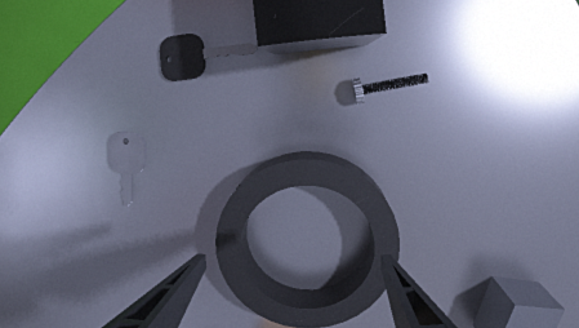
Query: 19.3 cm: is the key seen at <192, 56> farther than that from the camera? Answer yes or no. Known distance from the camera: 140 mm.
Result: No
